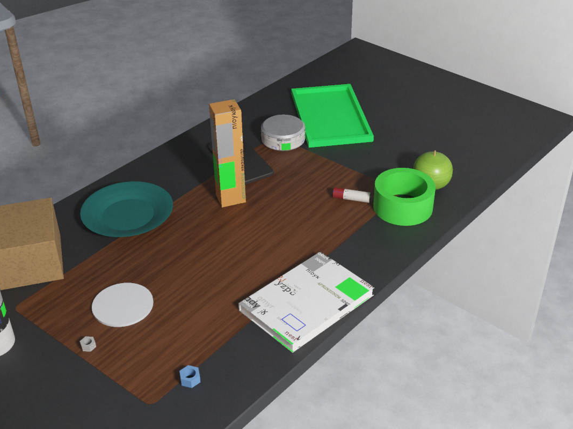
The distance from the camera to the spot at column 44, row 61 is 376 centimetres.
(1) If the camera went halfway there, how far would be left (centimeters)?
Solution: 188 centimetres
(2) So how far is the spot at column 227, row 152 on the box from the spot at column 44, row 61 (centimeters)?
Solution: 248 centimetres
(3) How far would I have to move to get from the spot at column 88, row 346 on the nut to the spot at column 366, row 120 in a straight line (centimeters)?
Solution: 85 centimetres
